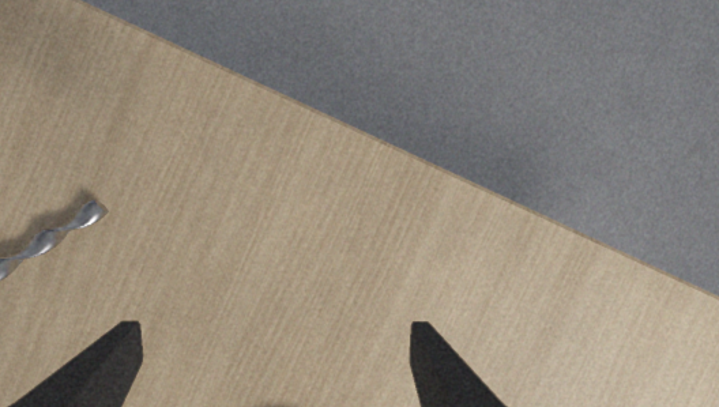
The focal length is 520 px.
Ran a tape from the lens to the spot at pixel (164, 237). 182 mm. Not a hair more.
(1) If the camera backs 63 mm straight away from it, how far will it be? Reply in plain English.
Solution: It works out to 245 mm.
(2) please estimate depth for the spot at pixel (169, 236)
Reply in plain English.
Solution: The z-distance from the camera to the spot at pixel (169, 236) is 182 mm.
